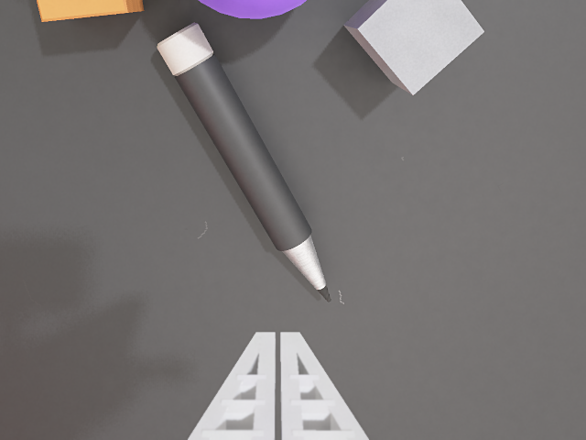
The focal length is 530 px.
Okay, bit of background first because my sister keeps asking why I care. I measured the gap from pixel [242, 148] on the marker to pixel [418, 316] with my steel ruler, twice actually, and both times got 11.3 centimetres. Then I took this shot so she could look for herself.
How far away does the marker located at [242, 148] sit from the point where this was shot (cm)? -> around 18.5 centimetres
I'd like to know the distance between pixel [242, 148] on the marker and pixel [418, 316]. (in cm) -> 11.3 centimetres
